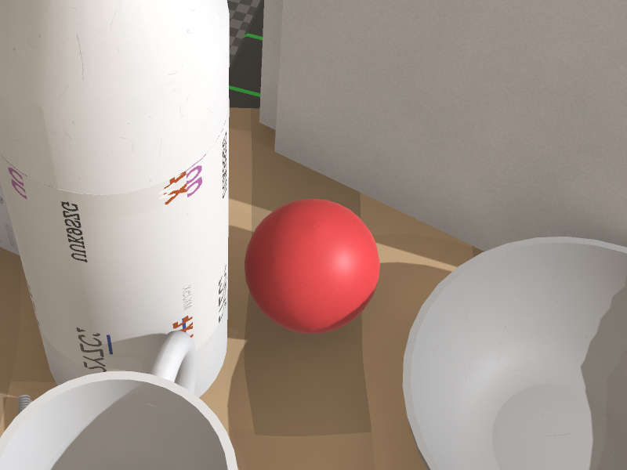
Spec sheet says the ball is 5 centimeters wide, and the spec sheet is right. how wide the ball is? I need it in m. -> 0.05 m wide.
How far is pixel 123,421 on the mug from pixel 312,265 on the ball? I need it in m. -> 0.093 m
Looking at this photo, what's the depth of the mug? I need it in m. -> 0.338 m.
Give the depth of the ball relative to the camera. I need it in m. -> Depth: 0.394 m.
